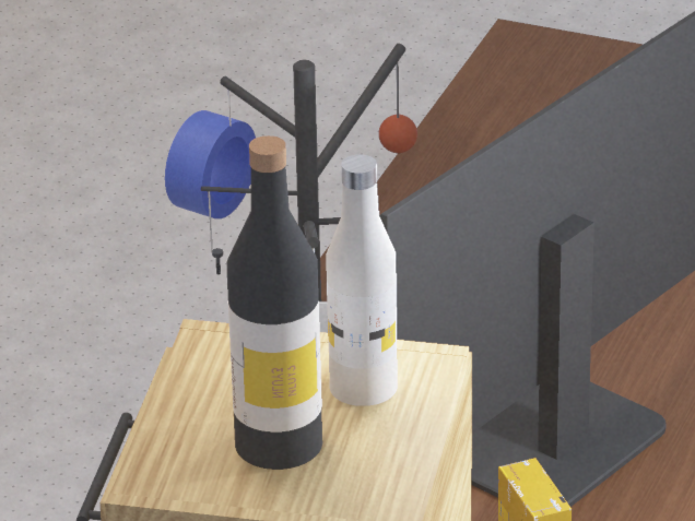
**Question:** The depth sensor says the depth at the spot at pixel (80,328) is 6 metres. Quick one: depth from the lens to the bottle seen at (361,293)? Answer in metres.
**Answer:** 3.29 metres from the camera.

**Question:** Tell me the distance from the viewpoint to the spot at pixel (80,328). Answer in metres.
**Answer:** It's 6 metres away.

